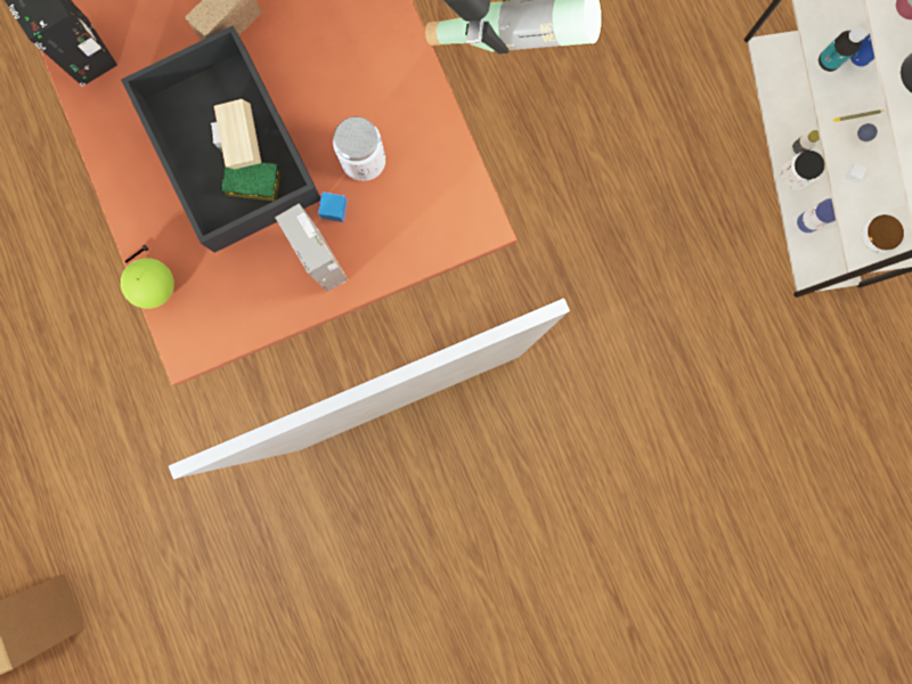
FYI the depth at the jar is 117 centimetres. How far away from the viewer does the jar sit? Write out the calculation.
Distance ≈ 117.0 cm, as given
Answer: 117.0 cm
